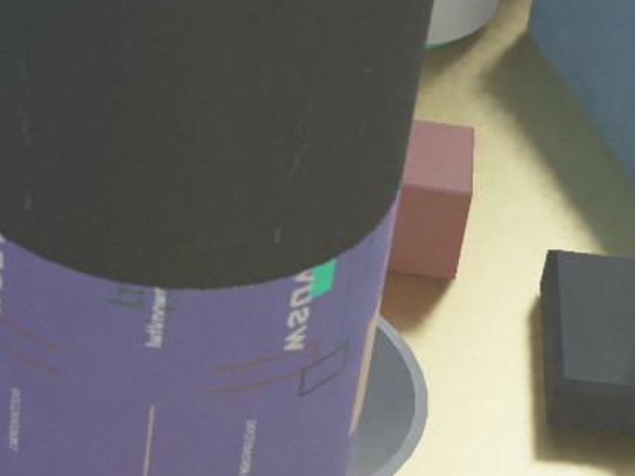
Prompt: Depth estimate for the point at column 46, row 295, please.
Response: 36.4 cm

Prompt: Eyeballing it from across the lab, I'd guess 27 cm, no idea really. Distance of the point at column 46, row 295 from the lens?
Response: 36.4 cm

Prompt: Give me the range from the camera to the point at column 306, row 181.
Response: 35.2 cm

